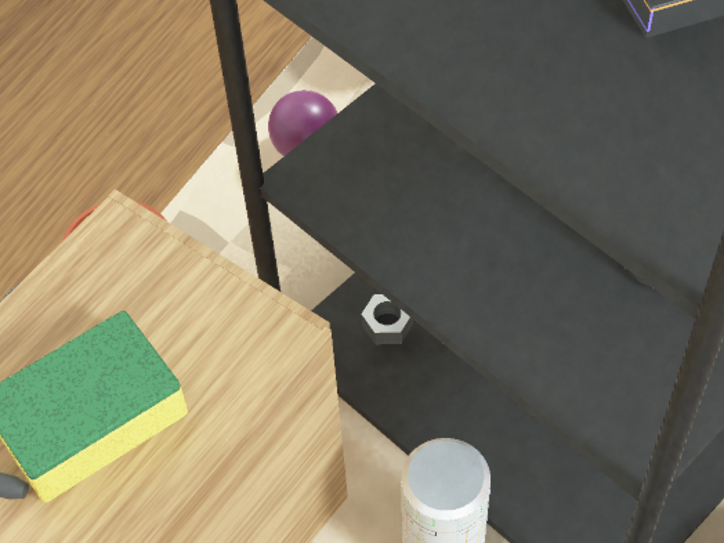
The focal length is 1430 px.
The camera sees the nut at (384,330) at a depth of 102 cm.
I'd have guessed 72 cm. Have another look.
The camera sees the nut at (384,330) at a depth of 102 cm.
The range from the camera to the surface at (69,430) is 72.6 cm.
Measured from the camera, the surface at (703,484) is 96.5 cm away.
